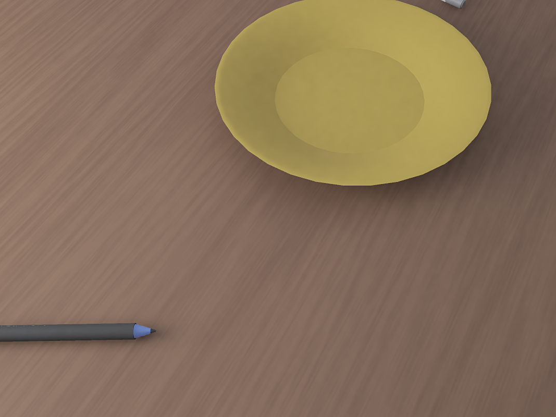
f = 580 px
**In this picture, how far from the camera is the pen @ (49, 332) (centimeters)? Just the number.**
28.8

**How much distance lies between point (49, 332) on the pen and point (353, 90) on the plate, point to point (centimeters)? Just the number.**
23.3

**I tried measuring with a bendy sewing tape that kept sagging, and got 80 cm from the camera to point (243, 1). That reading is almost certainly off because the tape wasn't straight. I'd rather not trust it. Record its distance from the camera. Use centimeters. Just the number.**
45

